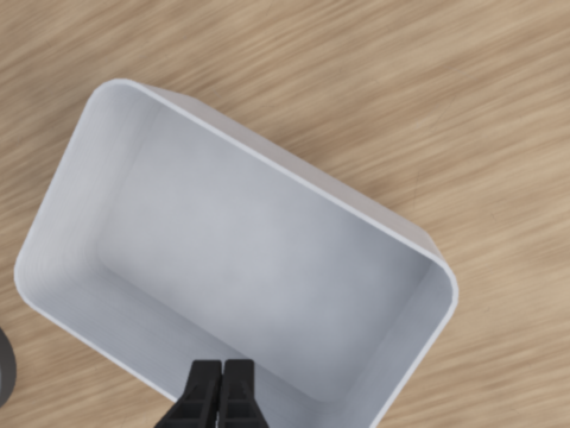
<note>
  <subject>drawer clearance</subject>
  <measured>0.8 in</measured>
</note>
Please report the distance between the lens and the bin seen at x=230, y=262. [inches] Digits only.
13.6
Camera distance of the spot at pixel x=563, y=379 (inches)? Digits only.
12.8
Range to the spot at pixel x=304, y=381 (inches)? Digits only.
13.7
